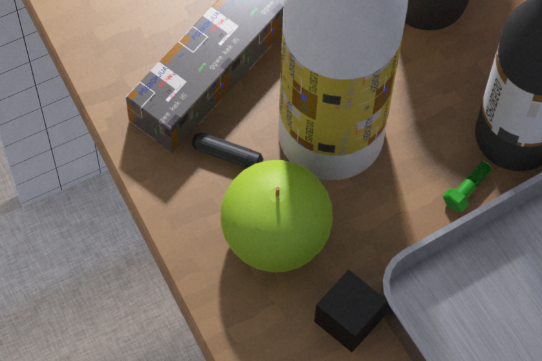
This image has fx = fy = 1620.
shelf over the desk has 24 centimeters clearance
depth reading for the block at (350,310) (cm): 107
